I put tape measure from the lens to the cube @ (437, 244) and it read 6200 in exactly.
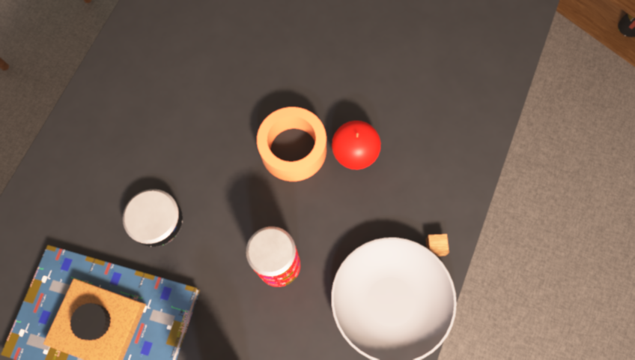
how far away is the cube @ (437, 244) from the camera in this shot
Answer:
That 6200 in doesn't fit this picture. I'd estimate 32.9 in.
